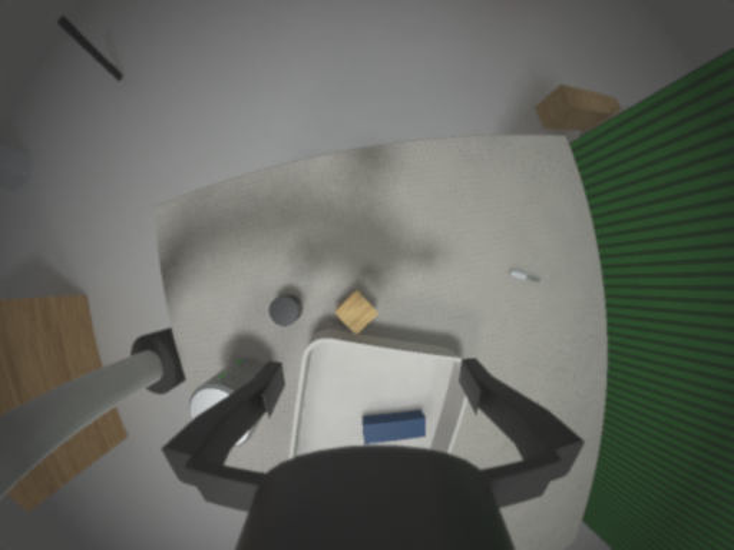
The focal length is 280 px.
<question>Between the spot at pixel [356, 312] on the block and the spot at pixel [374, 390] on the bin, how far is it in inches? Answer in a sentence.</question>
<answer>The spot at pixel [374, 390] on the bin and the spot at pixel [356, 312] on the block are 4.5in apart.</answer>
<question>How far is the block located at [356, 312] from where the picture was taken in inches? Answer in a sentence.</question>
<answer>The camera is separated from the block located at [356, 312] by 12.5in.</answer>
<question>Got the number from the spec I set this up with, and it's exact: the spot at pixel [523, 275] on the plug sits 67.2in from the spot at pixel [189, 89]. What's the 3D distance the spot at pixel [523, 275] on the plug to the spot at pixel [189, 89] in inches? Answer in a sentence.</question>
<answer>From the spot at pixel [523, 275] on the plug to the spot at pixel [189, 89] it is 67.2in.</answer>
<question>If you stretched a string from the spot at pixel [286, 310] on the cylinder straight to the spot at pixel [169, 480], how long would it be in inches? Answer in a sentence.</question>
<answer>A straight line from the spot at pixel [286, 310] on the cylinder to the spot at pixel [169, 480] would be 67.1in long.</answer>
